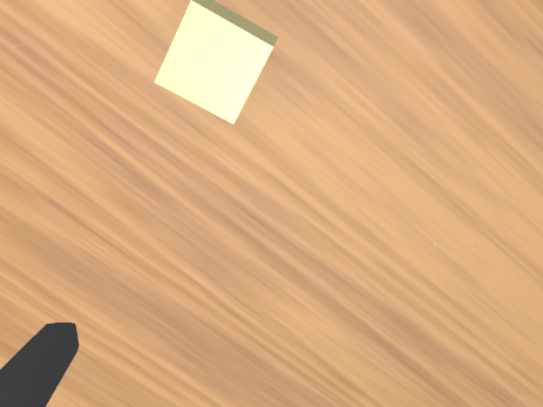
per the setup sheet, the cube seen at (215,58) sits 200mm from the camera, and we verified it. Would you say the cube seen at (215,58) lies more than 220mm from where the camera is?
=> no
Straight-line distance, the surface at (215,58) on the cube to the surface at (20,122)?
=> approx. 96mm
